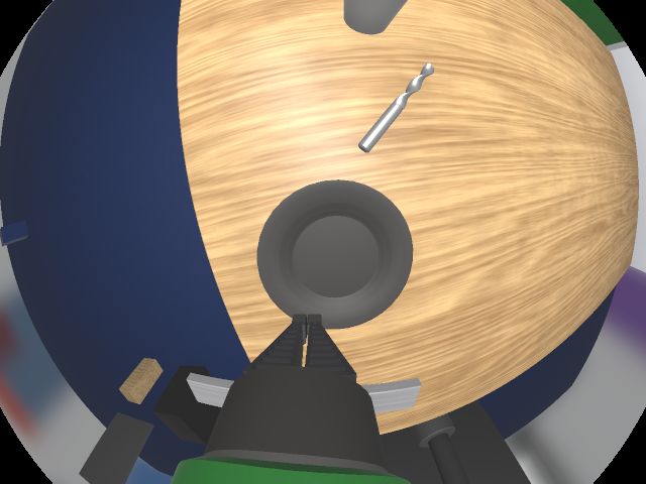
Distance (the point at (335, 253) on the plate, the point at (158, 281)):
114.3 centimetres
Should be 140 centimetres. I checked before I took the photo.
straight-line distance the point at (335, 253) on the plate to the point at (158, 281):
140 centimetres
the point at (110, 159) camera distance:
94.7 centimetres
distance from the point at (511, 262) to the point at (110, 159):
193.7 centimetres
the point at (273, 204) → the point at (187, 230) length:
108 centimetres
